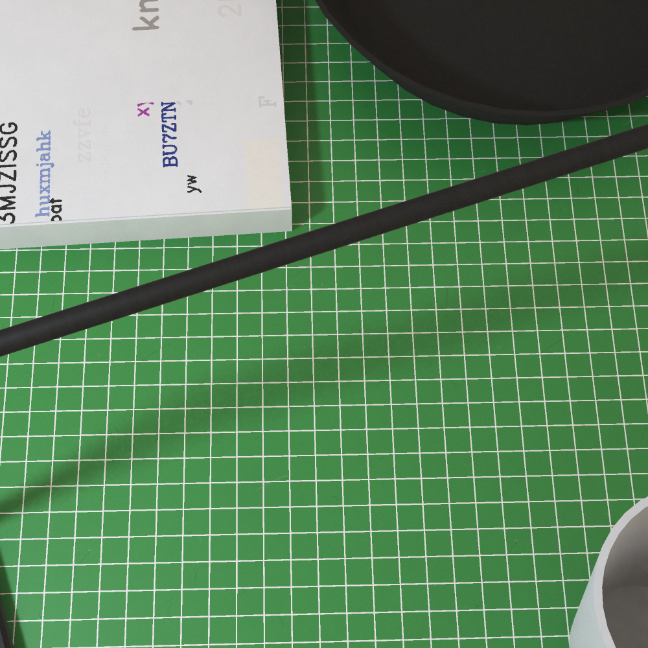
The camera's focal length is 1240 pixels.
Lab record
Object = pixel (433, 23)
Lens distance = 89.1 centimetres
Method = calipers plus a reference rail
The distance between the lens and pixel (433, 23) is 89.1 centimetres.
